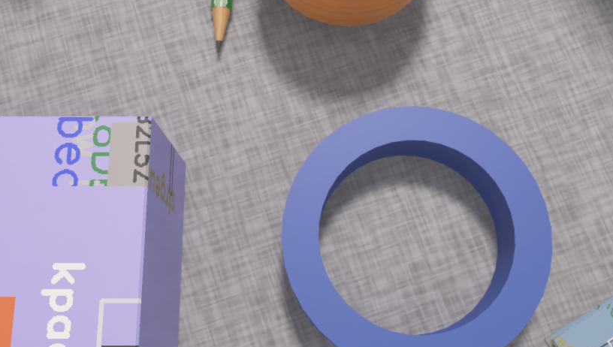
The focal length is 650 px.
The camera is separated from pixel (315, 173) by 0.258 m.
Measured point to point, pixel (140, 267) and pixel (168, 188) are 0.046 m apart.
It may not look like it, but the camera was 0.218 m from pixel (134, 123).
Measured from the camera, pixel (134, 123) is 0.218 m away.
